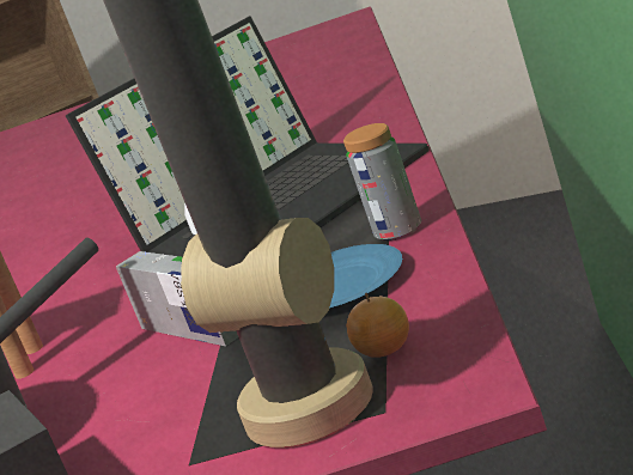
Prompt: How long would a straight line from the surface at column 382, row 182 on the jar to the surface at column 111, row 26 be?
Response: approx. 273.1 centimetres

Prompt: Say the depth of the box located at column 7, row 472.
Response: approx. 127.1 centimetres

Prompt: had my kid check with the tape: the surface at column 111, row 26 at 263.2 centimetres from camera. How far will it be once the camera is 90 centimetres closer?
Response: 173.2 centimetres

